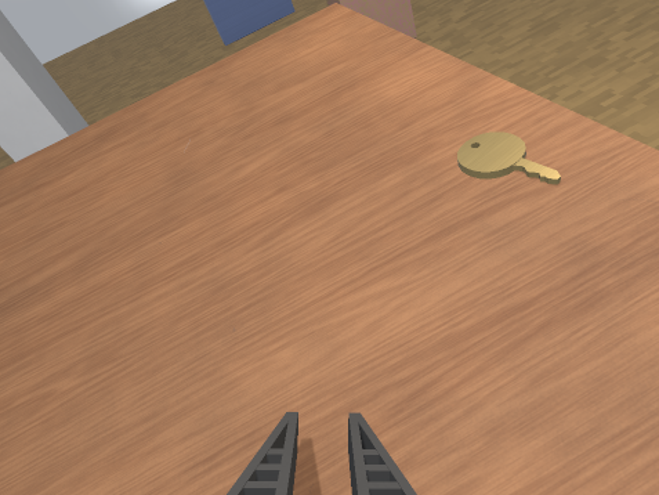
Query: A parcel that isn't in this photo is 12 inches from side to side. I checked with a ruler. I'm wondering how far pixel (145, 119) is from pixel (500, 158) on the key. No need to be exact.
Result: 11 inches.
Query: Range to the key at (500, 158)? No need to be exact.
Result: 8 inches.
